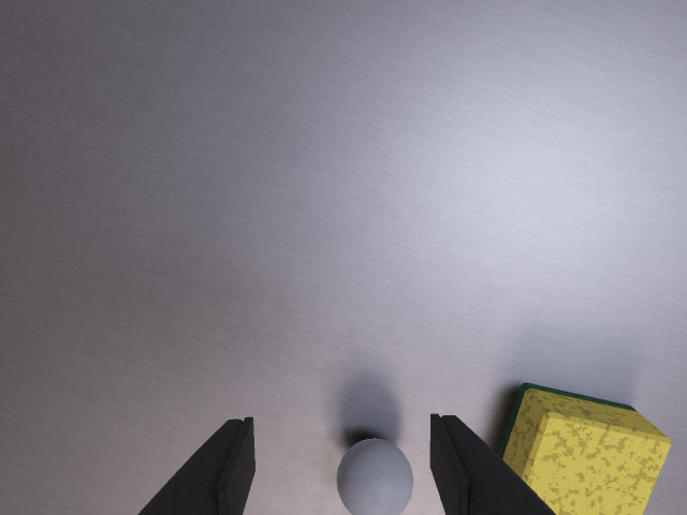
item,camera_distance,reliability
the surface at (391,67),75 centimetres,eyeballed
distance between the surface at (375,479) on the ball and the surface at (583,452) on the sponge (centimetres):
10
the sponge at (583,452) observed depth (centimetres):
23
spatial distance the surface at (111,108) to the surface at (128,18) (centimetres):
4
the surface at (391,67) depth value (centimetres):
22
